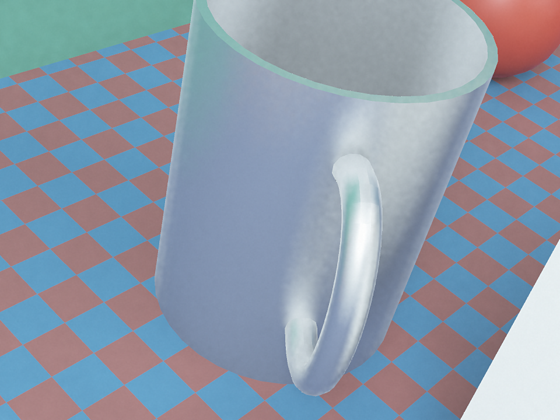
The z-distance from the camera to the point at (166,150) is 362 mm.
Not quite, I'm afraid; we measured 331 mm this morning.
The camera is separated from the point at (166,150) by 331 mm.
